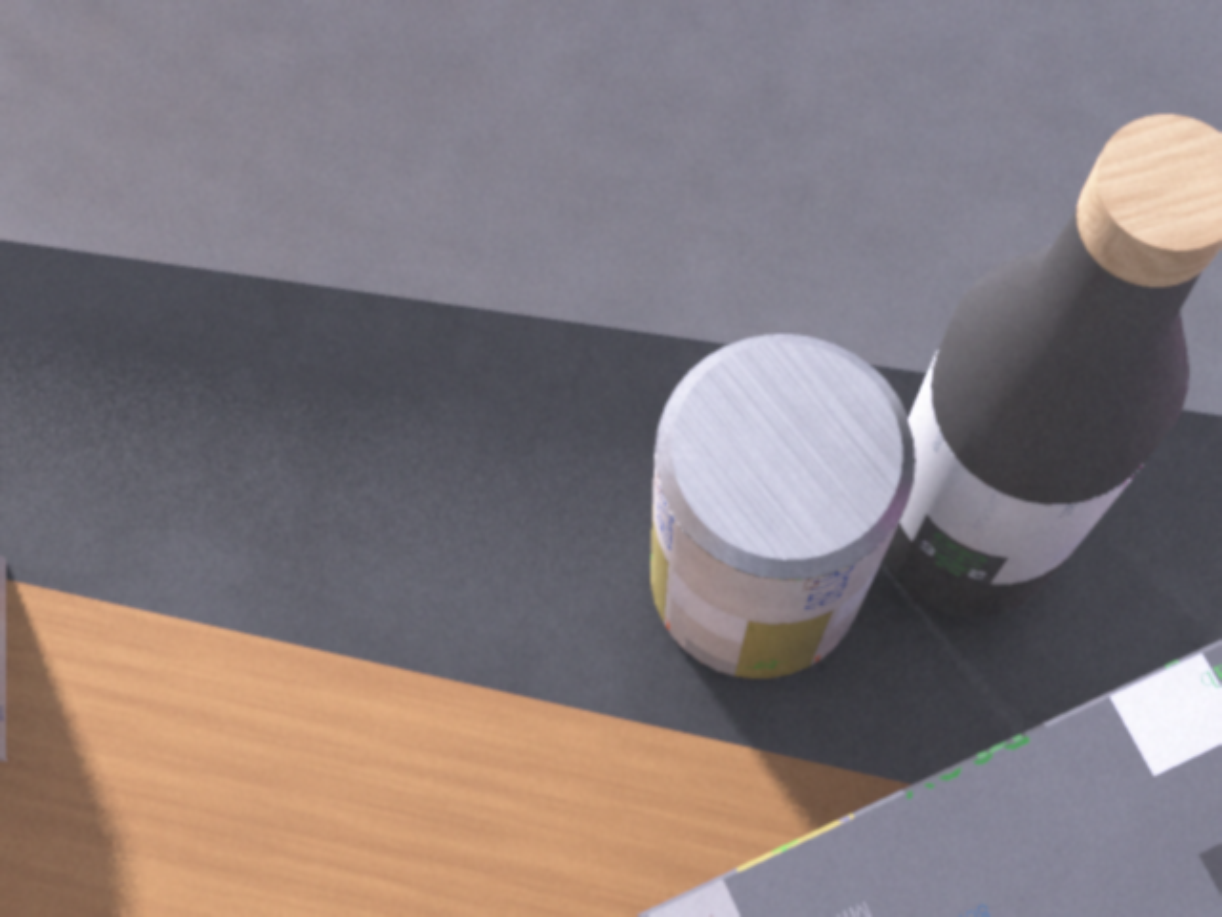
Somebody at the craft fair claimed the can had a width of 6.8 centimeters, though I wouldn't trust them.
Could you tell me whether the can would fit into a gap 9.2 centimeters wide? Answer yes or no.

Yes

